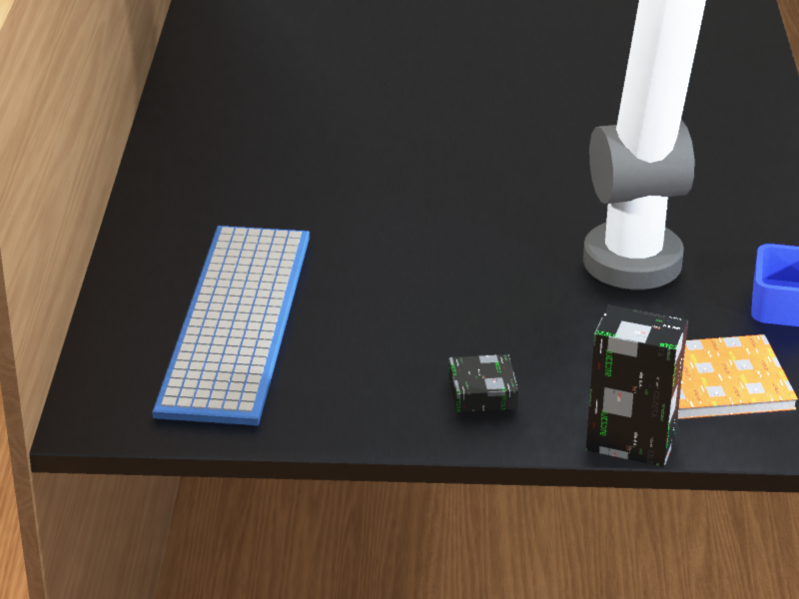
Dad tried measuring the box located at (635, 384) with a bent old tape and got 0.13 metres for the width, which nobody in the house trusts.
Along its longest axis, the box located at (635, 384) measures 0.18 metres.
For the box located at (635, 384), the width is 0.11 metres.
